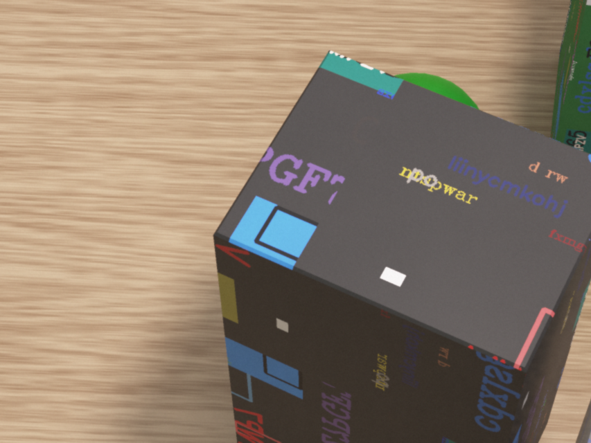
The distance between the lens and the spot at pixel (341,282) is 15.7 inches.
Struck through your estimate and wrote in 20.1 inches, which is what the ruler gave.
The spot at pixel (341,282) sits 20.1 inches from the camera.
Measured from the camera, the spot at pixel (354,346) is 21.2 inches away.
